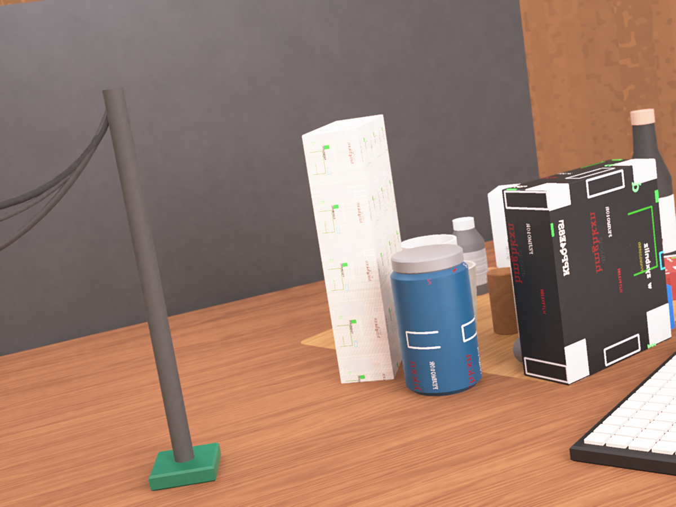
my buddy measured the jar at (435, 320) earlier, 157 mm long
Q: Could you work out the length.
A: 157 mm
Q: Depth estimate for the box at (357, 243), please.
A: about 1052 mm
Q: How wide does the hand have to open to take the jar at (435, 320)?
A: about 80 mm
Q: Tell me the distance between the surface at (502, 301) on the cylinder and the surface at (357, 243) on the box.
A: about 224 mm
